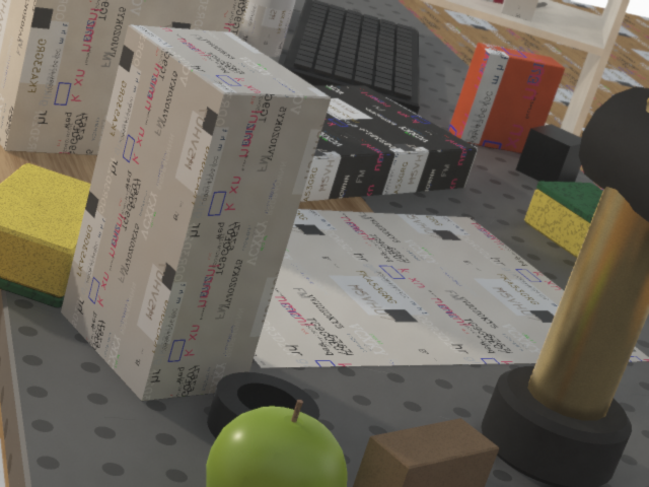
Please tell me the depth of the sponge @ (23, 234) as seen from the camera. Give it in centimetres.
Approximately 76.2 cm.
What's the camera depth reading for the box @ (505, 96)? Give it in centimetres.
124.3 cm.
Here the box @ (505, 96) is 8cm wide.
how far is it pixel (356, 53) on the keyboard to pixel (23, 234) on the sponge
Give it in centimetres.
Straight line: 69.9 cm.
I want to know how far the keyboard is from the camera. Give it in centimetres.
The depth is 139 cm.
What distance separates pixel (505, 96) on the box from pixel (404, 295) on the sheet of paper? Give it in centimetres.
I get 39.4 cm.
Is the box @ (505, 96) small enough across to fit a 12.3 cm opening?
Yes
